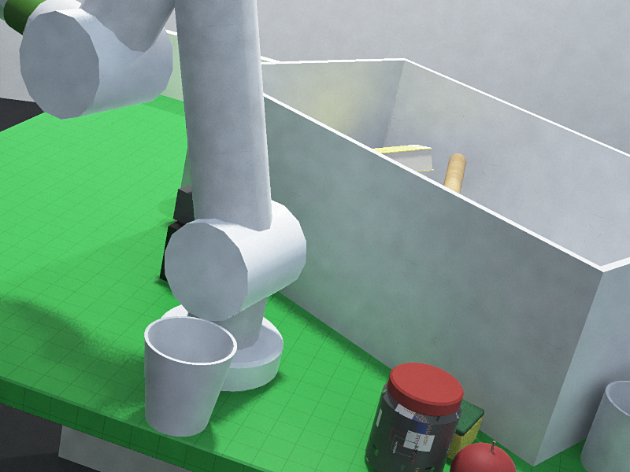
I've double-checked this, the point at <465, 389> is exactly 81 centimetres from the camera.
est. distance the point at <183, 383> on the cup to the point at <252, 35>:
25.1 centimetres.
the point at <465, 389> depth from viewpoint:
81 centimetres.
